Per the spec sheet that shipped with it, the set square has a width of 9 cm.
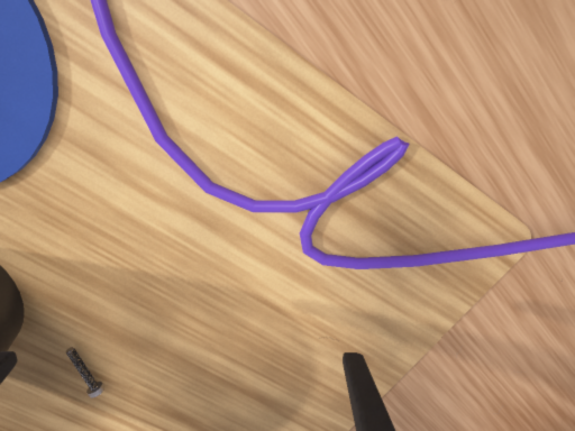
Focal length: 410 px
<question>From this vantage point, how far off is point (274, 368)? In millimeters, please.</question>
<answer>approx. 200 mm</answer>
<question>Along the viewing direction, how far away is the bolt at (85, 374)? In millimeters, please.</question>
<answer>approx. 193 mm</answer>
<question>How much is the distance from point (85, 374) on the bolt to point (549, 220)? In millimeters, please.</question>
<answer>approx. 219 mm</answer>
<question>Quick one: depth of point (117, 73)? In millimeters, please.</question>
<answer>approx. 150 mm</answer>
